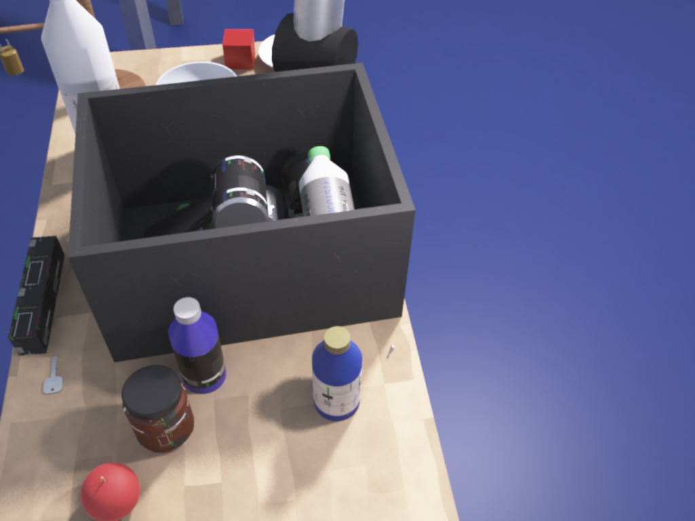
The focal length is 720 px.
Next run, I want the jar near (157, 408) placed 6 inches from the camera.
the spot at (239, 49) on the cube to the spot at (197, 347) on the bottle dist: 28 inches
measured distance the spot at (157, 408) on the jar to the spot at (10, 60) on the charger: 27 inches
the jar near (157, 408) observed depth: 32 inches
